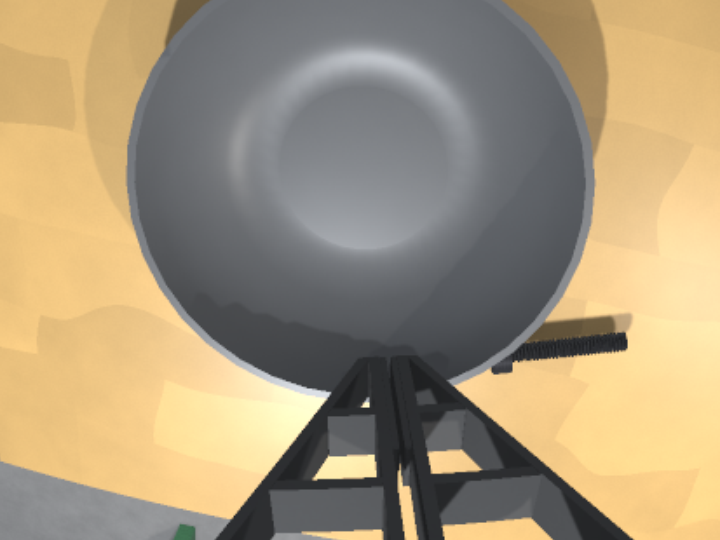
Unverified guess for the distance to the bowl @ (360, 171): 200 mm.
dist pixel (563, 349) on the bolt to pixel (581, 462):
68 mm.
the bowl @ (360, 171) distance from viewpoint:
236 mm.
